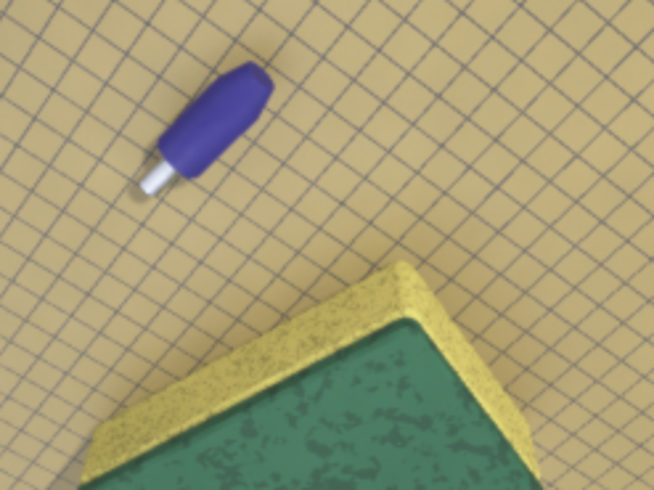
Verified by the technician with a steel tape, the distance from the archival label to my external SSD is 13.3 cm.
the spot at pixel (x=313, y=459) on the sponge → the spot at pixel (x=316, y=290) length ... 4 cm
